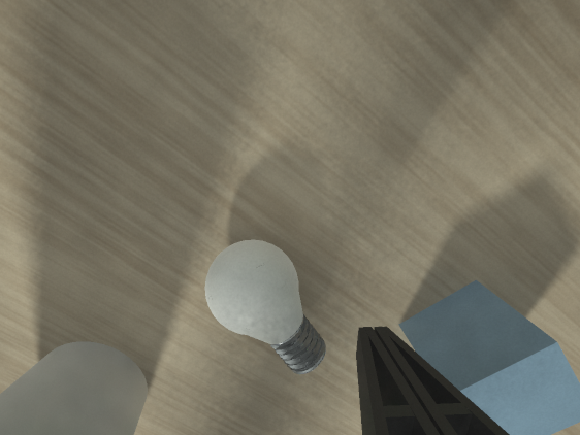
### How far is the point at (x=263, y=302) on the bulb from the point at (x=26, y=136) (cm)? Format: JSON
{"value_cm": 10}

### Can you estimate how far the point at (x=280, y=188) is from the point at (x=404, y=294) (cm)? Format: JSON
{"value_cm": 6.9}

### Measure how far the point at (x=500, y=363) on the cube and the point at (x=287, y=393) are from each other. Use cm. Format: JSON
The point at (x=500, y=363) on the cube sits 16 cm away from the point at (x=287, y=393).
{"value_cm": 16}

